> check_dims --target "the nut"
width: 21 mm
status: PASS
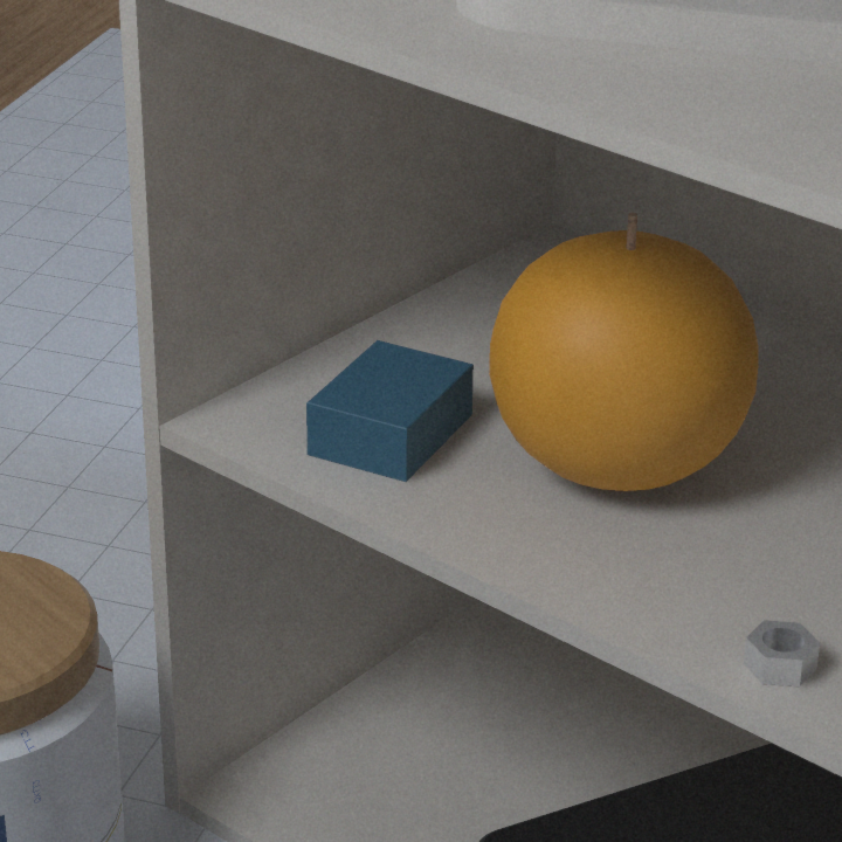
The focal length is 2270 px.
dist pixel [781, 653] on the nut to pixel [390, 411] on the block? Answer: 167 mm
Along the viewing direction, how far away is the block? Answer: 756 mm
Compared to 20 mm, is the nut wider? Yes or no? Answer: yes
